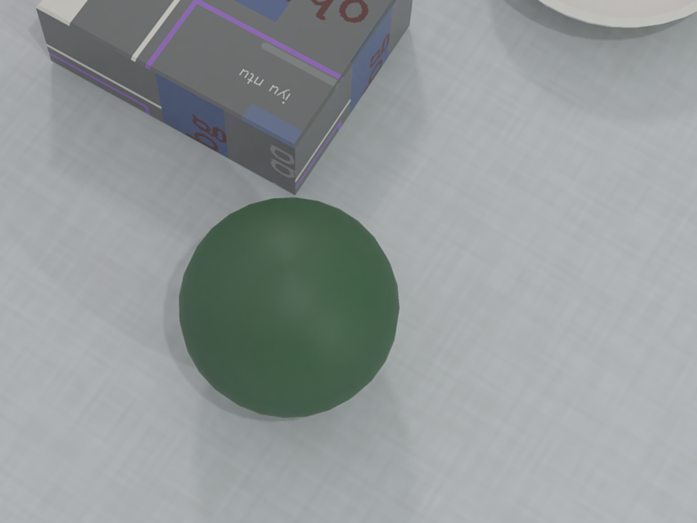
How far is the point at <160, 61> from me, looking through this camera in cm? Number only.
42.9

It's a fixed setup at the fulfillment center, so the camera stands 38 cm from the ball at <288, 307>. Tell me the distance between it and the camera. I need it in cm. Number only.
38

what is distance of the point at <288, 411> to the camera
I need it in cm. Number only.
39.7

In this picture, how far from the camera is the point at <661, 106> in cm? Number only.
46.8

